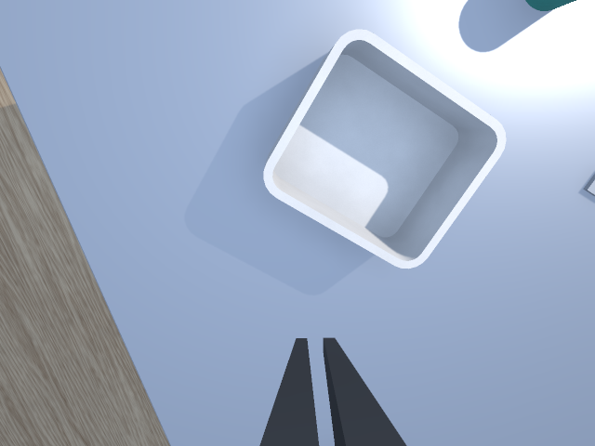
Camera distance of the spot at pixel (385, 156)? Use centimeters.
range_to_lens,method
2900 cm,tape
2900 cm can't be right. It looks like about 31.2 cm.
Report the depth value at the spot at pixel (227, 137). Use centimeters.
30.4 cm
